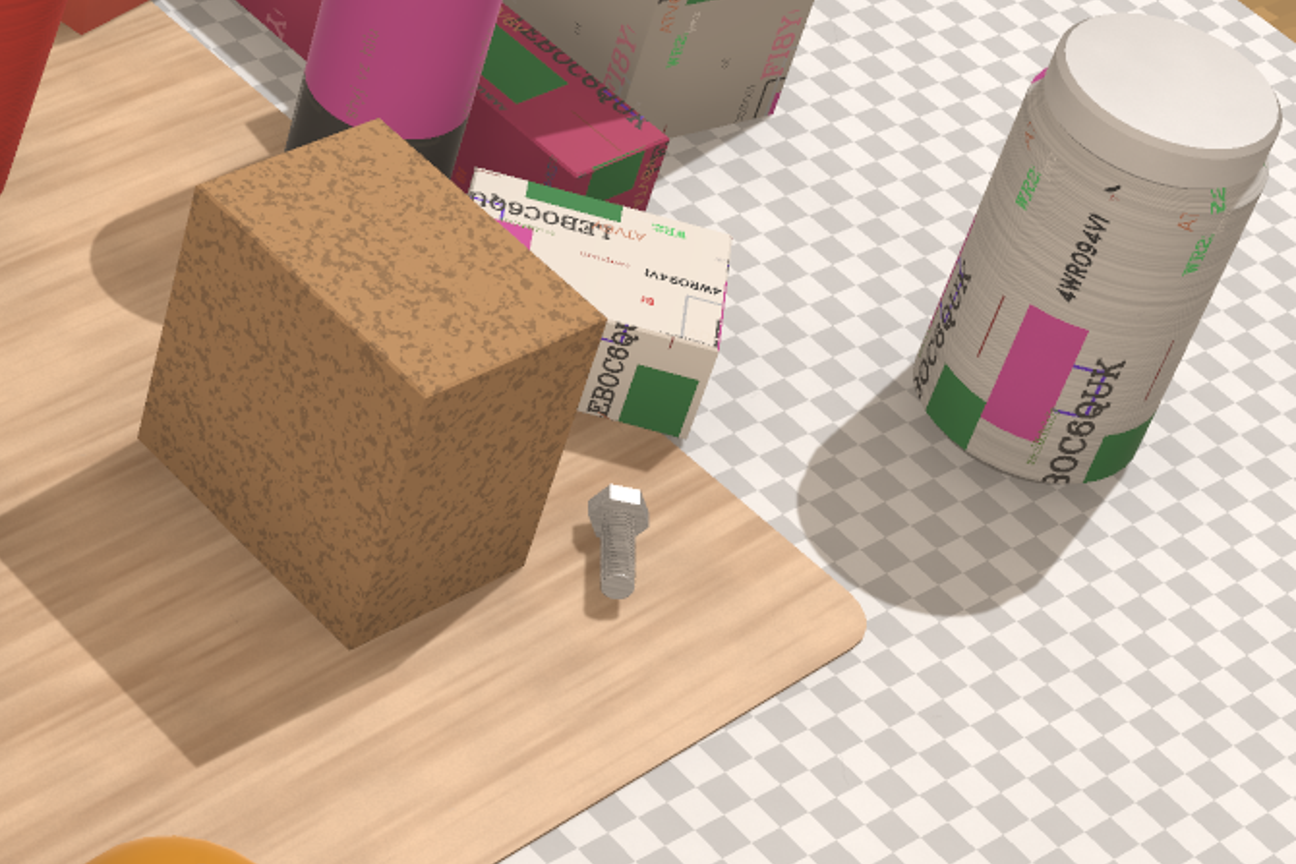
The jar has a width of 0.071 meters.
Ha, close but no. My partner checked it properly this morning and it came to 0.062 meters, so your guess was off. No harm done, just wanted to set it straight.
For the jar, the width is 0.062 meters.
